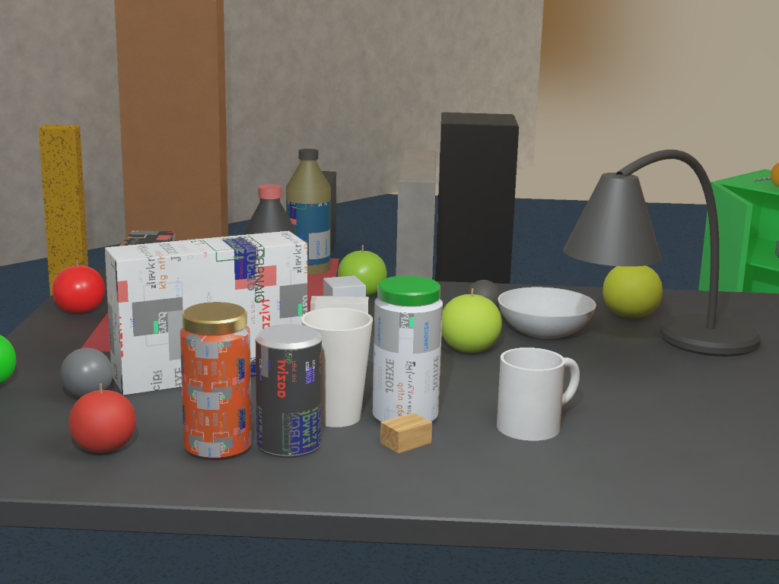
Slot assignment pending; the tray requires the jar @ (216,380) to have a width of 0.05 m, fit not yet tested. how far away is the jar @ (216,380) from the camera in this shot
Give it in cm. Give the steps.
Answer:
Actual size: about 6.6 cm
Edges: (182, 381), (250, 380)
Size in pixels = sqrt((250 - 182)^2 + (381 - 380)^2) = 68 px
Focal length: about 1130 px
Distance from the camera = focal length * actual size / size in pixels = 1130 * 6.6 / 68 = 109.7 cm
